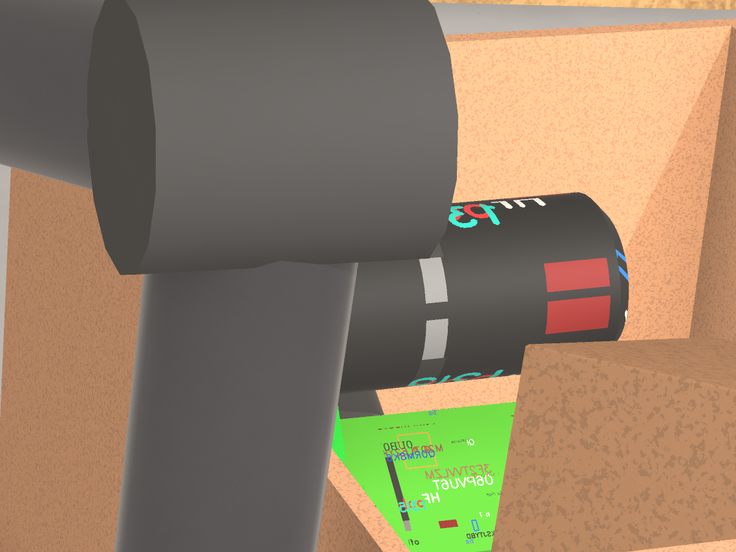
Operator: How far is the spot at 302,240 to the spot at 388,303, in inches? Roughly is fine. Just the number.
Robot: 14
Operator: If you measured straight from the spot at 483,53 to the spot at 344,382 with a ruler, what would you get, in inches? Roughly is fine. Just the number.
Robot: 7
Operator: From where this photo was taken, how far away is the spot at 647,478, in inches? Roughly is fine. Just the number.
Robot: 43
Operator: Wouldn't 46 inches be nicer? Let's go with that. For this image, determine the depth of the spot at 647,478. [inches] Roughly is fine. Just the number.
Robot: 43
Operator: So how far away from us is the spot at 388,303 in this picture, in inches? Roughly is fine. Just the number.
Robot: 47
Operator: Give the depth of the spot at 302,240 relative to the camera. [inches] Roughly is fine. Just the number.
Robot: 33
